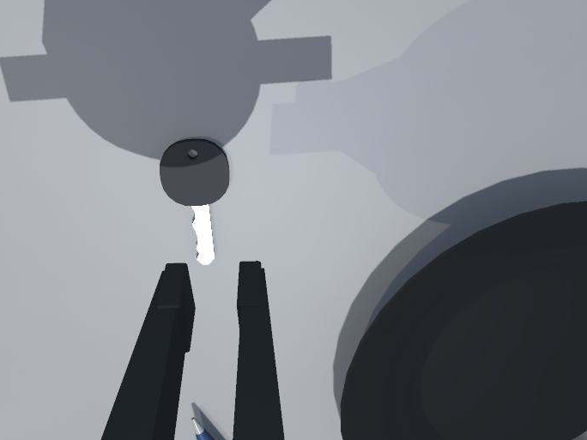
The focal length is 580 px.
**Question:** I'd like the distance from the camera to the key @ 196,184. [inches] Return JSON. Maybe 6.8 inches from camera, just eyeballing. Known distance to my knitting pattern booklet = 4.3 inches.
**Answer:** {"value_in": 9}

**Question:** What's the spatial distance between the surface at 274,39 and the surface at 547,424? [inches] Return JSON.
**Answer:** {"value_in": 9.5}

